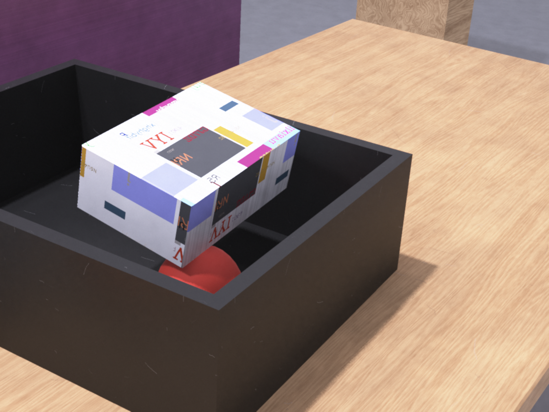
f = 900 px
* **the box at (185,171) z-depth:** 0.701 metres
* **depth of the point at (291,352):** 0.694 metres
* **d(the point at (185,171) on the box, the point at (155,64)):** 0.925 metres
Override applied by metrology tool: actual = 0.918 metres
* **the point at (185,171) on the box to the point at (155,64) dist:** 0.918 metres
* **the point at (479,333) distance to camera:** 0.767 metres
